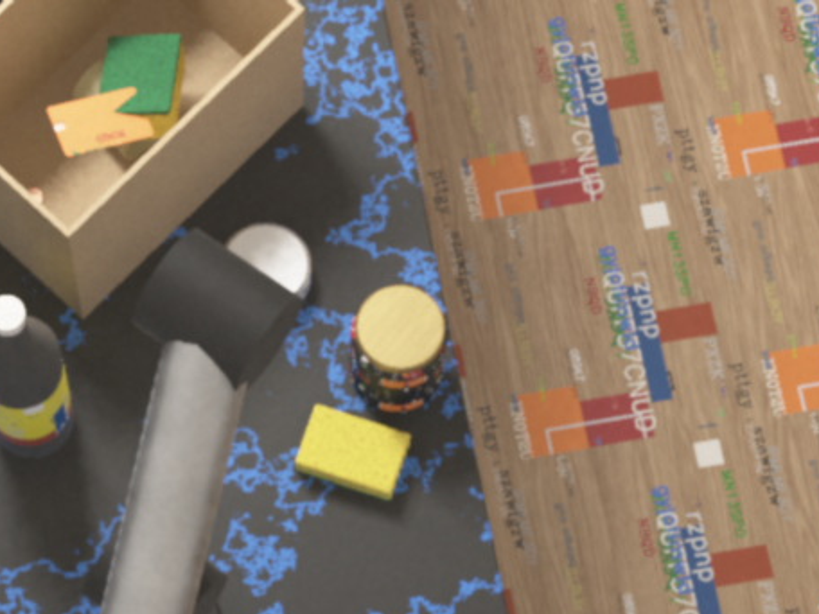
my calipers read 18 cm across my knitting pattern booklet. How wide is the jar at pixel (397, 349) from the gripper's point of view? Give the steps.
Depth: about 291.0 cm
Endpoints: (351, 343), (444, 354)
Span in the image = sqrt((444 - 351)^2 + (354 - 343)^2) = 94 px
Focal length: about 3250 px
True span = depth * span in the image / focal length = 291.0 * 94 / 3250 = 8.4 cm
